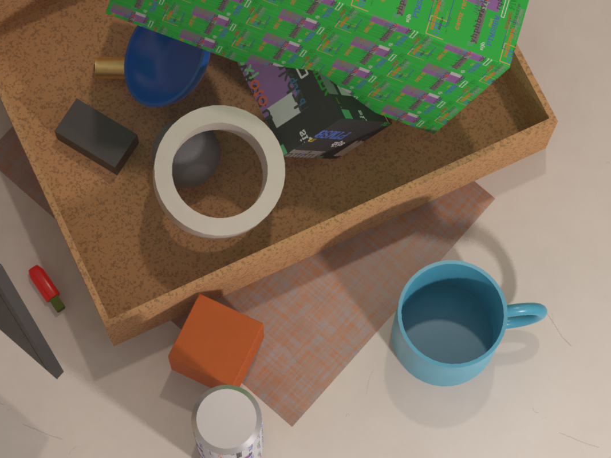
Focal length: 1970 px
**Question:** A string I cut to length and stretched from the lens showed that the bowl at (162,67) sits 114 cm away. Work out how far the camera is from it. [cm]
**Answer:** 114

